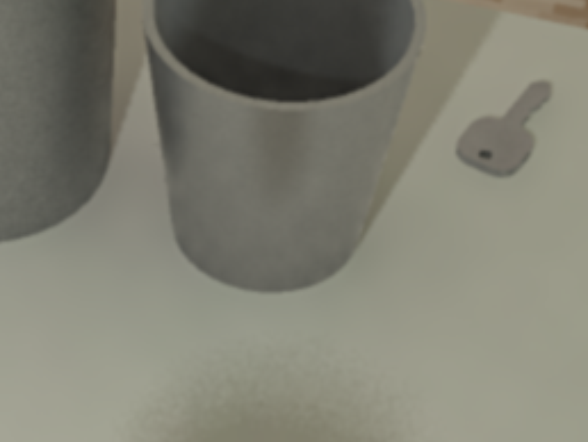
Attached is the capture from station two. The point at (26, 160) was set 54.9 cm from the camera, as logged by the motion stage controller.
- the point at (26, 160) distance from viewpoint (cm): 54.9
